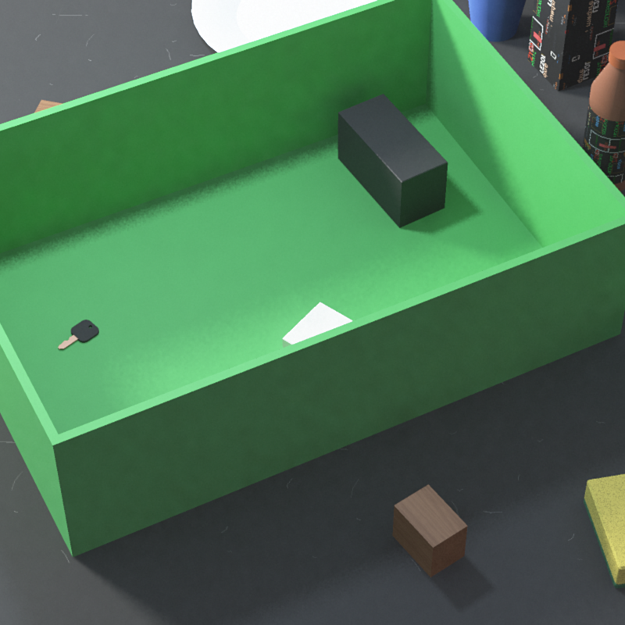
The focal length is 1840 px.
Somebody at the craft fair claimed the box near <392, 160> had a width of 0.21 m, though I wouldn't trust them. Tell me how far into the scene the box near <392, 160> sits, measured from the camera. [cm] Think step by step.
Physical size ≈ 8.7 cm
Endpoints: (362, 185), (420, 134)
Size in pixels = √((420 - 362)² + (185 - 134)²) = 77 px
Depth = focal length × physical size / size in pixels = 1840 × 8.7 / 77 = 207.9 cm
